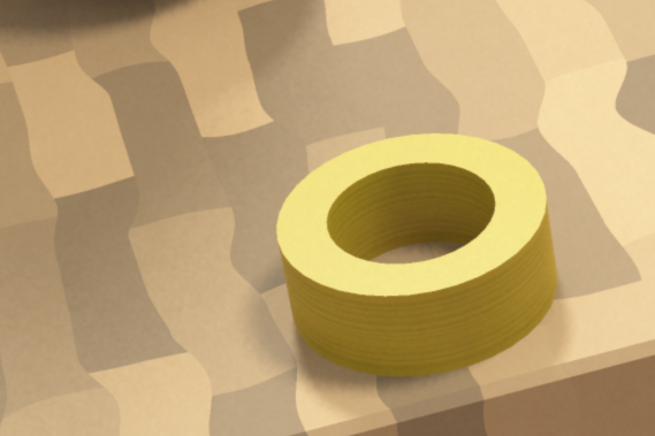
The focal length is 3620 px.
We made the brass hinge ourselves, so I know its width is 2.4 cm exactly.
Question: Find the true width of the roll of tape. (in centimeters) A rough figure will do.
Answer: 5 cm

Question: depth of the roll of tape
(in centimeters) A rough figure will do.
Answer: 66 cm

